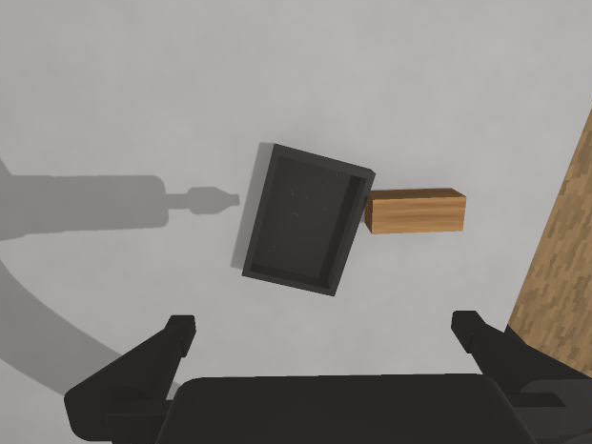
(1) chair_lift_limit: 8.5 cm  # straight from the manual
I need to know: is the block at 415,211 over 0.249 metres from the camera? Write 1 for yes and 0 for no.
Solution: 1
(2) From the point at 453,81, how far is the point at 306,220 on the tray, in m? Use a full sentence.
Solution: Taking depth into account, the point at 306,220 on the tray and the point at 453,81 are 0.171 metres apart.
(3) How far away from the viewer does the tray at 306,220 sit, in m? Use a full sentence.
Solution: Relative to the camera, the tray at 306,220 sits at a depth of 0.354 metres.
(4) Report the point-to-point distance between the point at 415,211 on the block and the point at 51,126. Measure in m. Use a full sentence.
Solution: The point at 415,211 on the block and the point at 51,126 are 0.311 metres apart.
